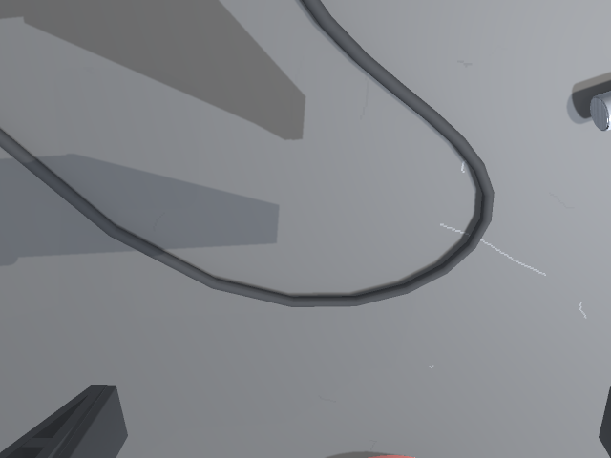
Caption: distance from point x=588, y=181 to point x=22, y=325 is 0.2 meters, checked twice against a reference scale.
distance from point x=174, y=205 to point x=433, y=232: 0.09 meters
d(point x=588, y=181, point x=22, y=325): 0.2 meters
